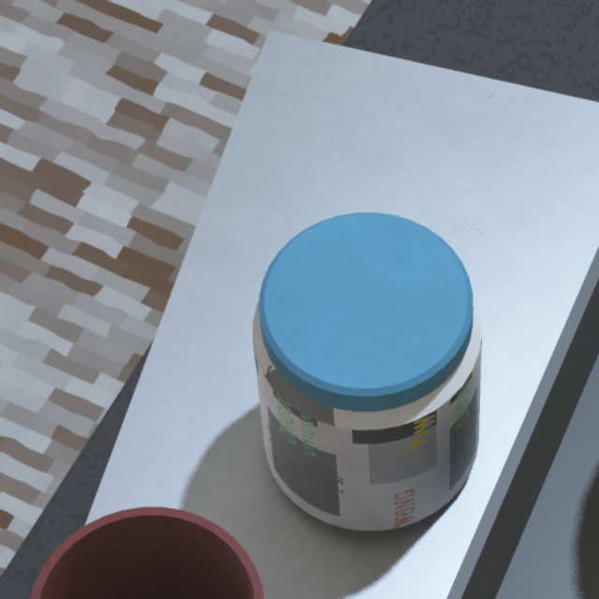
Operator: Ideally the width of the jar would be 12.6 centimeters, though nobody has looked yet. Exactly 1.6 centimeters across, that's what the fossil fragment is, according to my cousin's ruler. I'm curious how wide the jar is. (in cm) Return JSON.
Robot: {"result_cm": 7.8}
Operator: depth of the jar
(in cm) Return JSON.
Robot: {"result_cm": 94.6}
